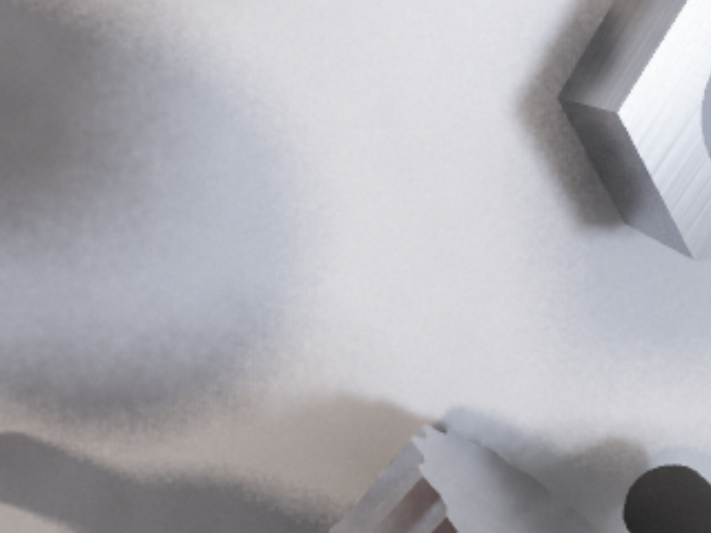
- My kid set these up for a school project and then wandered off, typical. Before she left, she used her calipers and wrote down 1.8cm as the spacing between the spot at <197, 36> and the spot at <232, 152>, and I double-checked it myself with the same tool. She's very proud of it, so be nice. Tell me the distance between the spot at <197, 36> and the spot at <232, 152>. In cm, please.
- 1.8cm.
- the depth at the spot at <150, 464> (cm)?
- 14.1cm.
